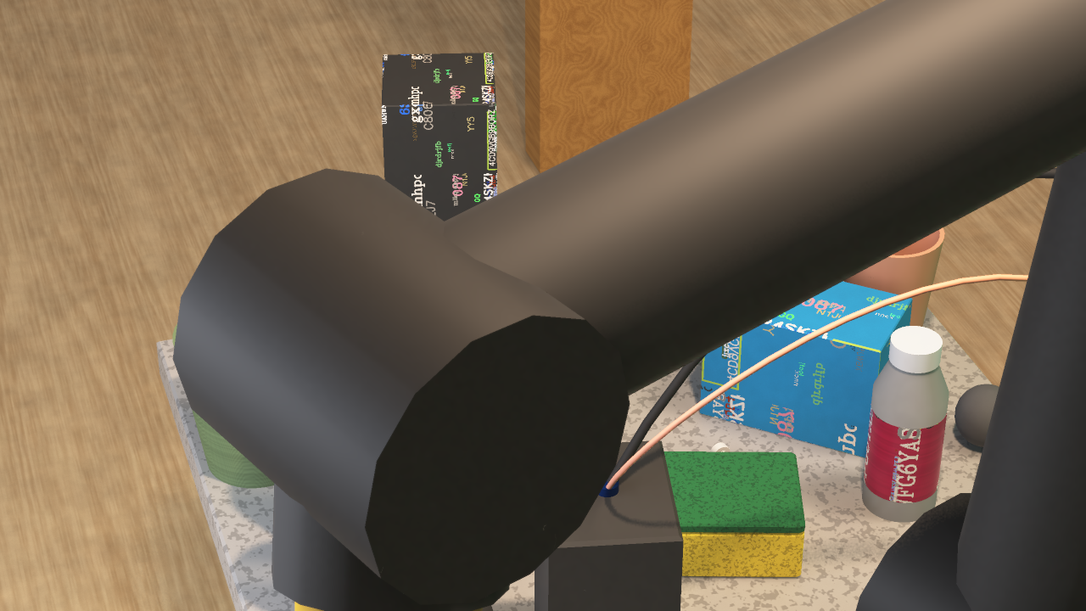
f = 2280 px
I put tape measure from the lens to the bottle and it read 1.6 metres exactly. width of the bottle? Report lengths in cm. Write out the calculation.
Distance = 160.0 cm (as stated)
Endpoints: (870, 419), (945, 428)
Size in the image = √((945 − 870)² + (428 − 419)²) = 76 px
Actual size = distance × size in the image / focal length = 160.0 × 76 / 2280 = 5.3 cm
